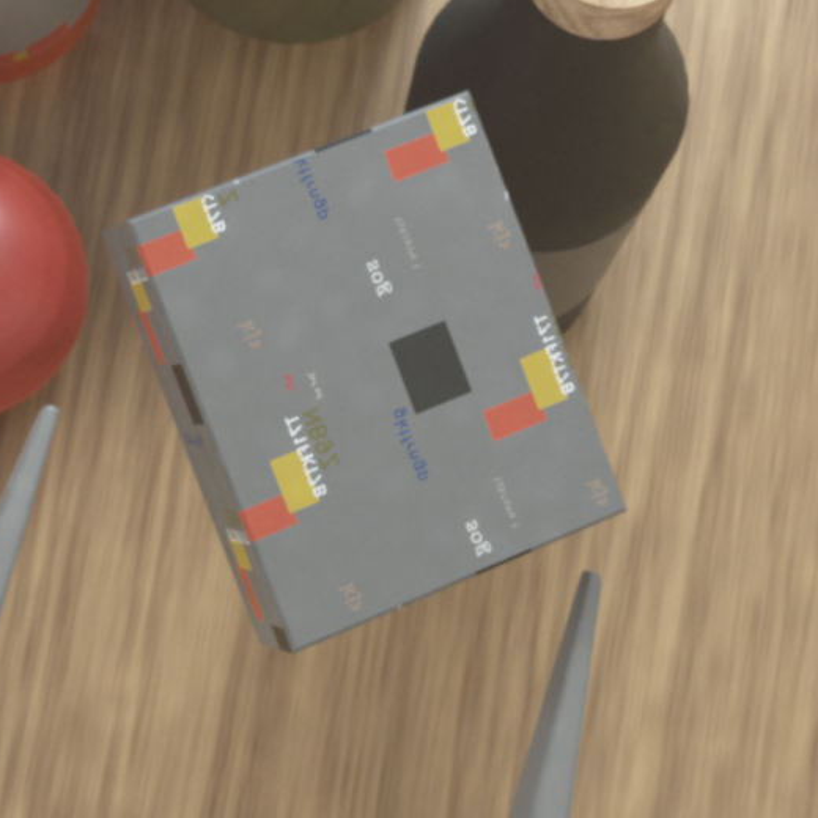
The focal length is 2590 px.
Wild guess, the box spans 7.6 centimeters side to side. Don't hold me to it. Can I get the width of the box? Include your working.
Distance ~ 47.1 cm
Endpoints: (184, 447), (549, 306)
Size in the image = sqrt((549 - 184)**2 + (447 - 306)**2) = 391 px
Real size = distance * size in the image / focal length = 47.1 * 391 / 2590 = 7.1 cm
